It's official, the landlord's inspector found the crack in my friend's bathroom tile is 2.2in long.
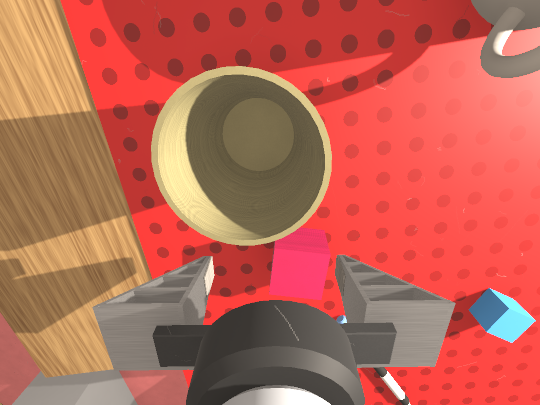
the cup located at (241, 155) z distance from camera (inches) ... 8.9
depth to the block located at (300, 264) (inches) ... 8.5
